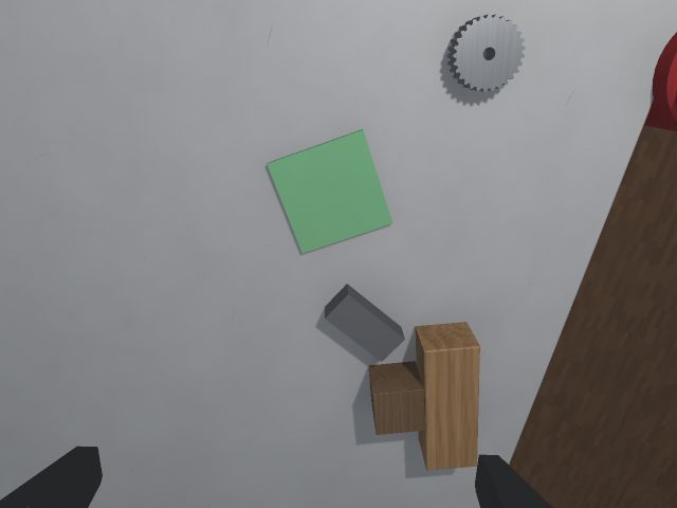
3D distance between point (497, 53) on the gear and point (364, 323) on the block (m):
0.23
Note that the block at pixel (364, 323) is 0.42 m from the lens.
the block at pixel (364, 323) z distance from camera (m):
0.42
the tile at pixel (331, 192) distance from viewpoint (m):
0.4
